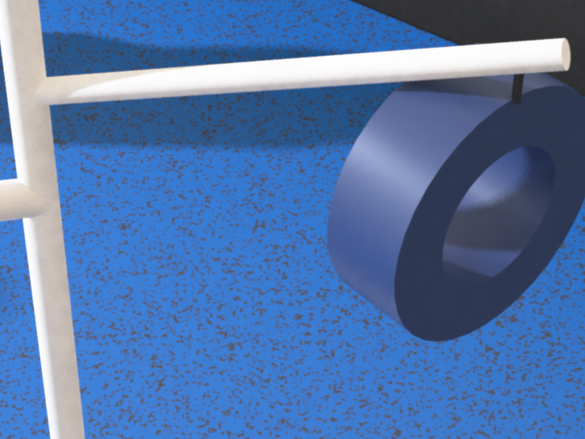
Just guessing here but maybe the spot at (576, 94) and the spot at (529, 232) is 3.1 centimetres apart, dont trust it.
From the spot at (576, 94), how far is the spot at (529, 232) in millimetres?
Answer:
33 mm
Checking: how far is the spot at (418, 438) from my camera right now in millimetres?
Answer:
675 mm
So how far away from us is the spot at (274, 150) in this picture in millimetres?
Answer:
825 mm
